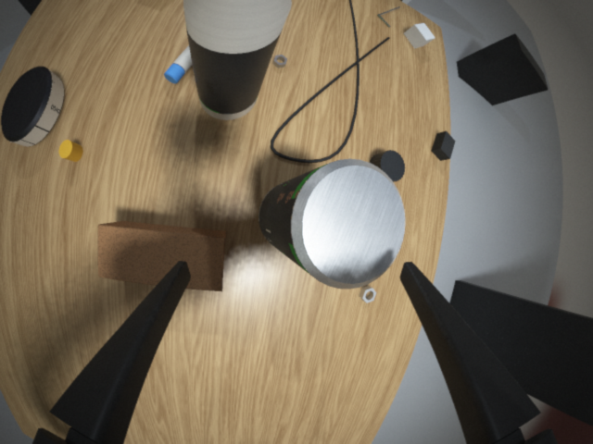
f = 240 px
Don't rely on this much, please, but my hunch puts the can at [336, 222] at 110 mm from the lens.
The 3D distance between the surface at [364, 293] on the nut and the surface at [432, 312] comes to 178 mm.
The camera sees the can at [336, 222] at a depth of 111 mm.
